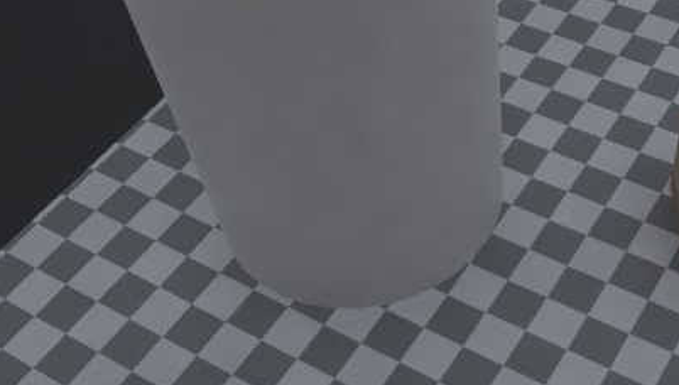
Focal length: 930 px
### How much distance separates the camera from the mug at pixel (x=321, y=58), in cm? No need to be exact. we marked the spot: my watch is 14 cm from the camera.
17 cm

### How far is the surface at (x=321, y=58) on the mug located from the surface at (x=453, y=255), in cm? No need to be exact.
8 cm

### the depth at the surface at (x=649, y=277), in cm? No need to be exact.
23 cm

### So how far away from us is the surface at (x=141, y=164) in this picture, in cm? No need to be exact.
28 cm

